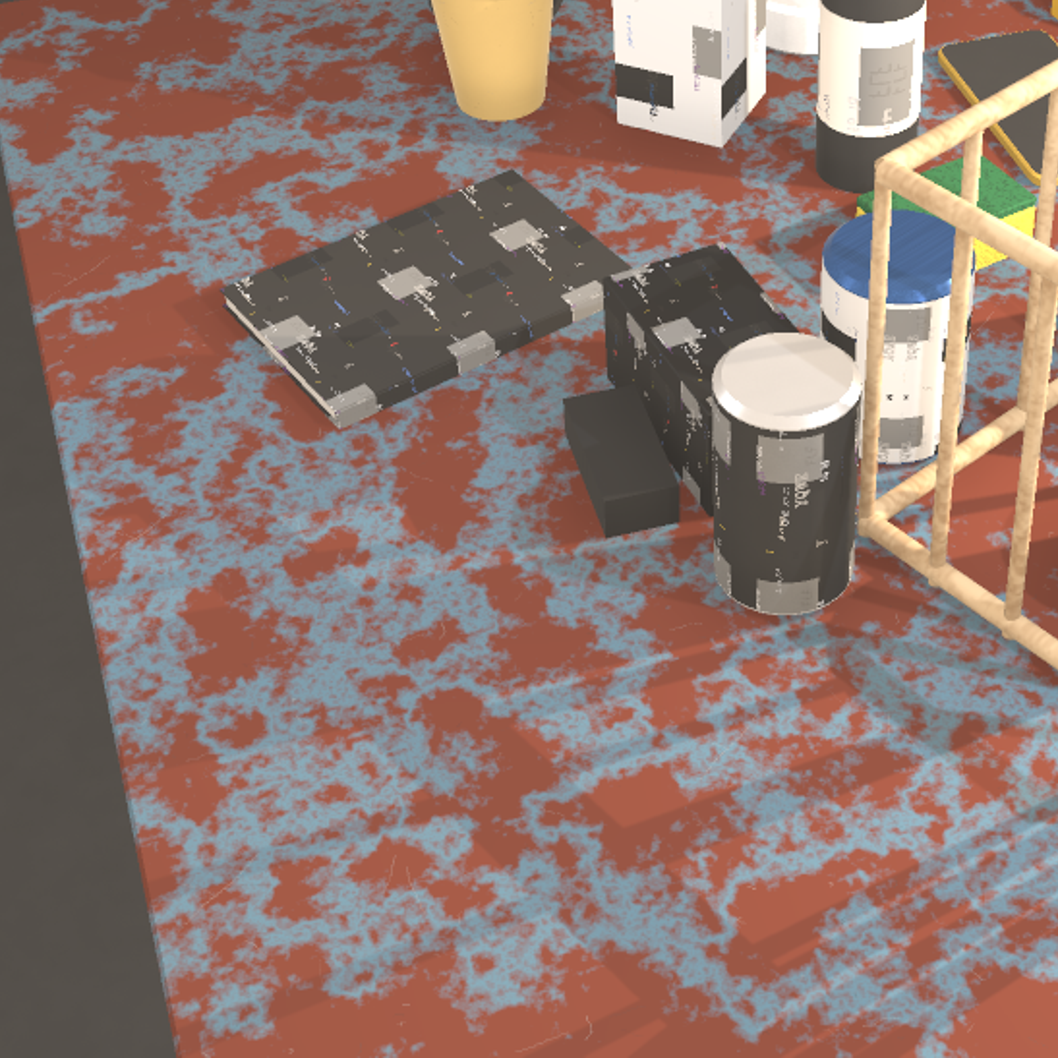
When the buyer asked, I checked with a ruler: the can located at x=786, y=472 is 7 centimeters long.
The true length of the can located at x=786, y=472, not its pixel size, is 7 centimeters.
